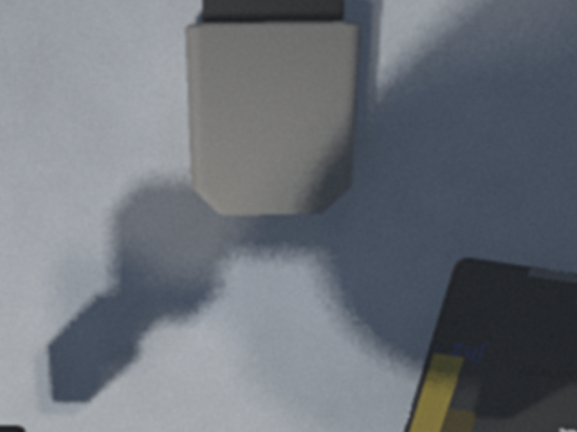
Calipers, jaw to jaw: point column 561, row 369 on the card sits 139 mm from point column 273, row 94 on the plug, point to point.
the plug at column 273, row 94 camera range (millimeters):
169
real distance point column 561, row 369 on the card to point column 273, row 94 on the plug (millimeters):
139
